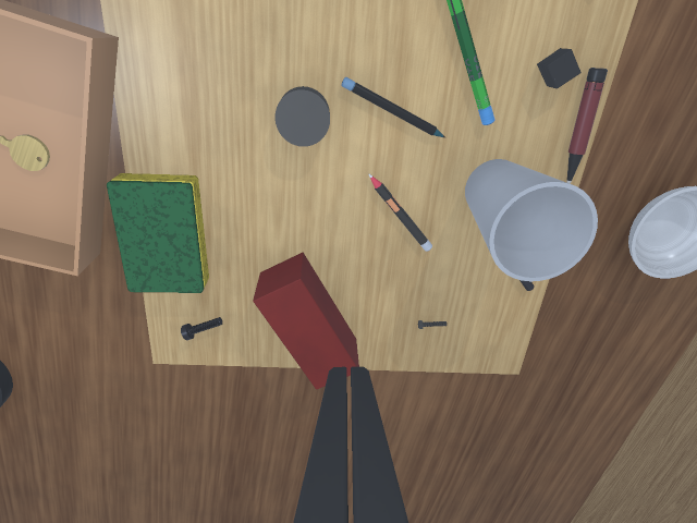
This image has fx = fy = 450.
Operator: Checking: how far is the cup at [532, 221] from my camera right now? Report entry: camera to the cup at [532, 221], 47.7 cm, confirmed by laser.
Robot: 47.7 cm
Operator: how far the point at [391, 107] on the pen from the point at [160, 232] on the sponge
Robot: about 27.2 cm
